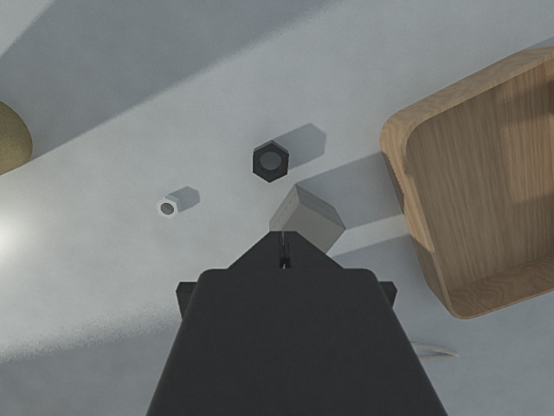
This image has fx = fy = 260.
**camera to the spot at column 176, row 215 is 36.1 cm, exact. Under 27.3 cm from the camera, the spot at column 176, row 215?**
No

